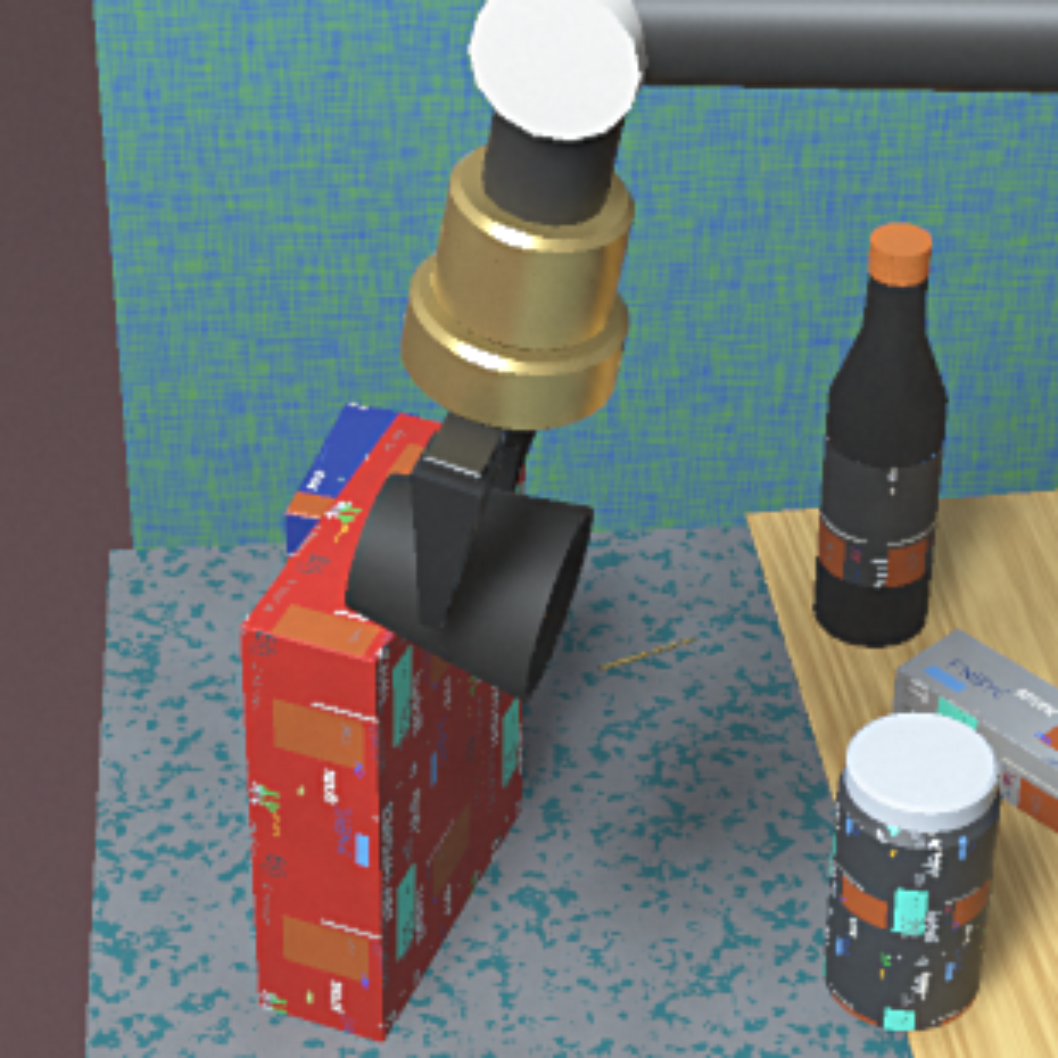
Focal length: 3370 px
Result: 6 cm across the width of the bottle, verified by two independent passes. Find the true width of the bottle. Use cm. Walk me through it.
Real size ≈ 6.0 cm (given)
Answer: 6.0 cm
